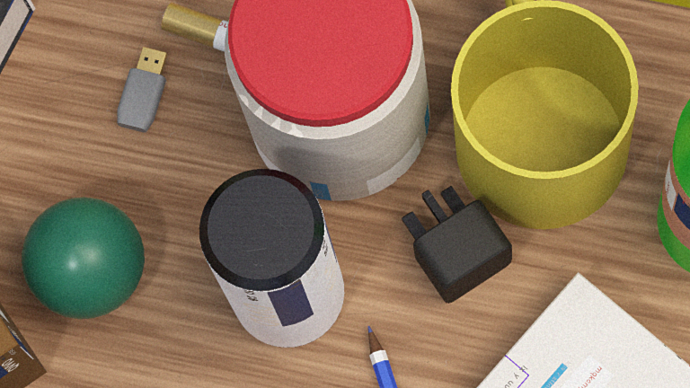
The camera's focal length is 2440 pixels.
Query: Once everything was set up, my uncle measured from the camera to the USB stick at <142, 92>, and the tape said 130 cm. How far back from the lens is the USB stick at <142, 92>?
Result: 130 cm.
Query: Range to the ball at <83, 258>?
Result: 122.6 cm.
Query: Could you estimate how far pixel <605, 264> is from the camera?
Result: 127.1 cm.
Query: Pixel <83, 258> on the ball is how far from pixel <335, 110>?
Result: 16.6 cm.
